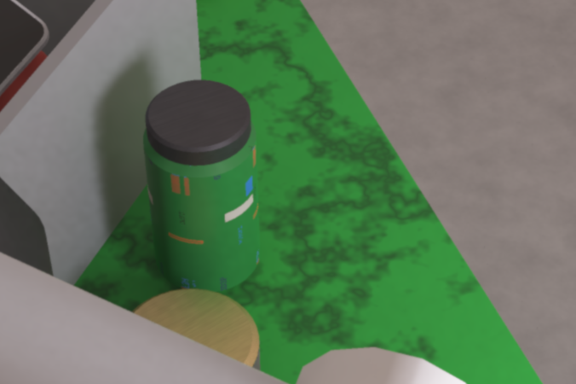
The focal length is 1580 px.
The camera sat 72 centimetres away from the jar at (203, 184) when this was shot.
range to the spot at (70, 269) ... 78 centimetres
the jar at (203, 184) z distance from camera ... 72 centimetres
